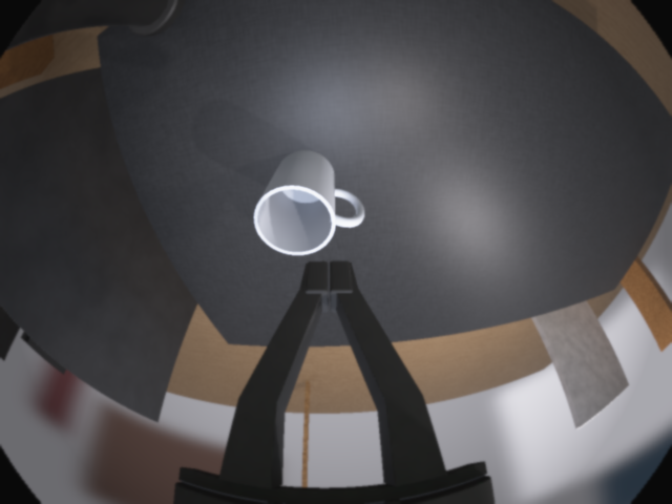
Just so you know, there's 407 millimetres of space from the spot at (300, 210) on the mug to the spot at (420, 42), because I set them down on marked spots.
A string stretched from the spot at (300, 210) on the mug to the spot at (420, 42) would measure 407 millimetres.
